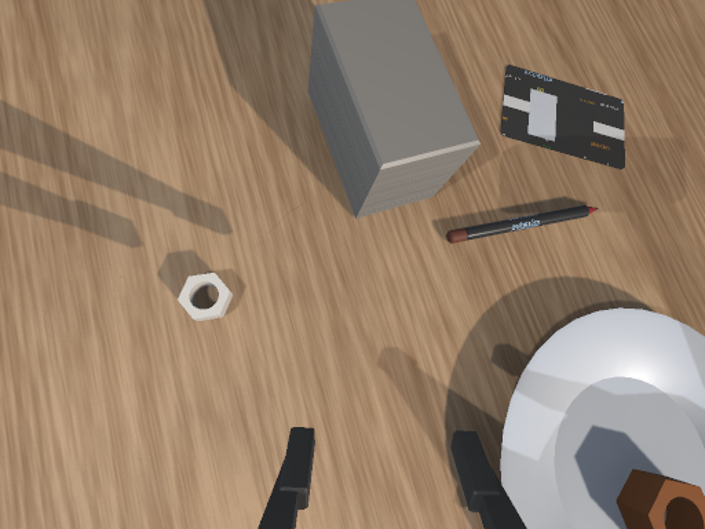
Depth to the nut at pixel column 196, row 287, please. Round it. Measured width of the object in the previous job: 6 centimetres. 17 centimetres
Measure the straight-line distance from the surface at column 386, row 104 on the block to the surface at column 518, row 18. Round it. 18 centimetres
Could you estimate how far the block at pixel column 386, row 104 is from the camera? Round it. 15 centimetres
